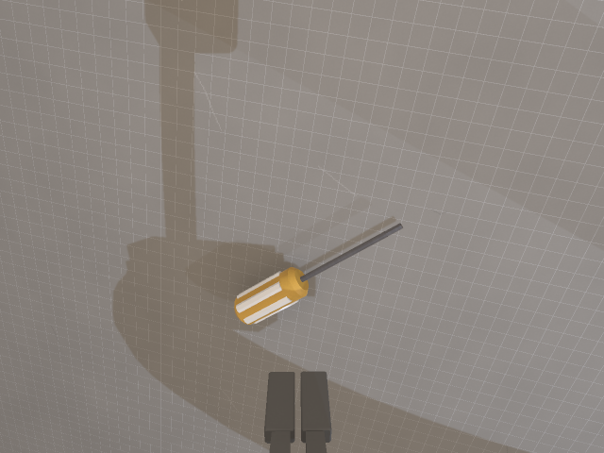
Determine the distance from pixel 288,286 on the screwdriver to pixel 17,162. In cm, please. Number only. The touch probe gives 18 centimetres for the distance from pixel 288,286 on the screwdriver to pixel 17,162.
18
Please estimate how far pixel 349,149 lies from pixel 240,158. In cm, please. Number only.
5.8
